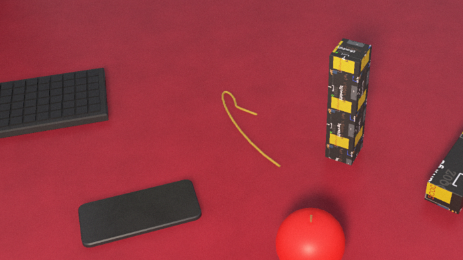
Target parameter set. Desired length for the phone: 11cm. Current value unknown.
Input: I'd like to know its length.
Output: 15.1cm
